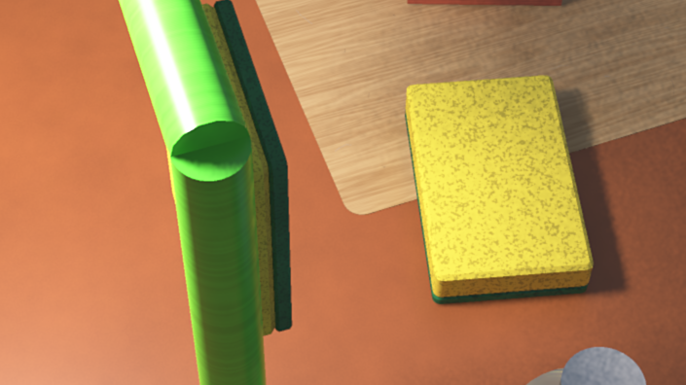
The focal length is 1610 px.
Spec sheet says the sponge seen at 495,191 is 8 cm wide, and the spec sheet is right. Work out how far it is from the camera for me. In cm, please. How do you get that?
True span = 8.0 cm (from the question)
Endpoints: (417, 200), (573, 177)
Span in pixels = sqrt((573 - 417)^2 + (200 - 177)^2) = 158 px
Distance from the camera = focal length * true span / span in pixels = 1610 * 8.0 / 158 = 81.5 cm
